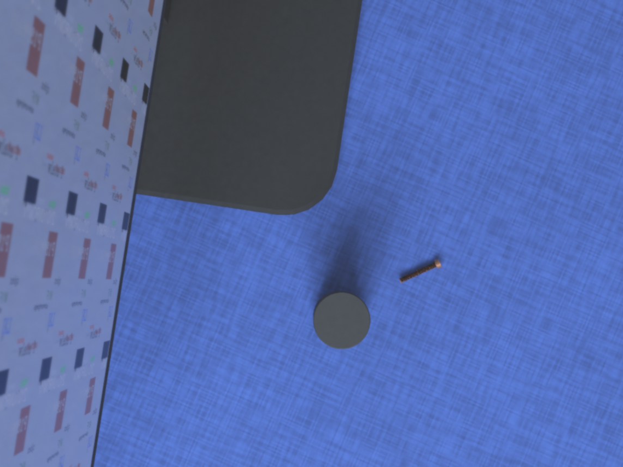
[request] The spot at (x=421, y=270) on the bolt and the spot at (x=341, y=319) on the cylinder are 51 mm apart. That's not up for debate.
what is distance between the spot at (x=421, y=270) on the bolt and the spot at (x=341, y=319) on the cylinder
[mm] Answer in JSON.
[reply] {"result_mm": 51}
